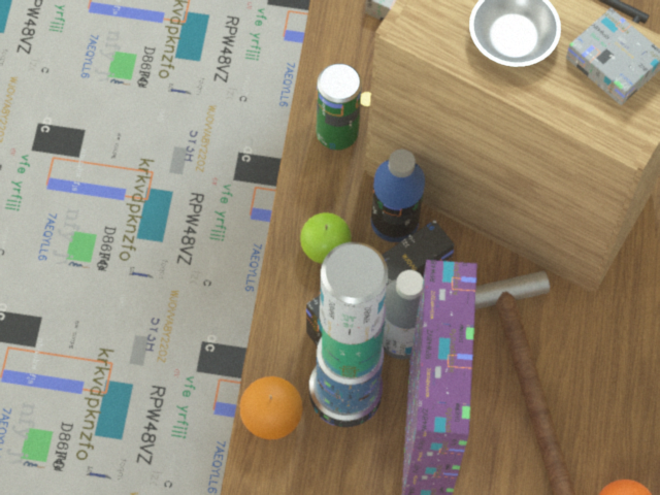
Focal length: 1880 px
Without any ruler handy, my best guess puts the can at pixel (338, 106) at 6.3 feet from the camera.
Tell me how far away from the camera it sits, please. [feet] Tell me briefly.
Approximately 7.3 feet.

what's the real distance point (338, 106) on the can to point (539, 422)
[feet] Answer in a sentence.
The distance is about 1.4 feet.

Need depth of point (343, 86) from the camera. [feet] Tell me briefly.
Depth: 7.3 feet.

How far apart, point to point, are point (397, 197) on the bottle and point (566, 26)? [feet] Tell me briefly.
Estimated: 1 foot.

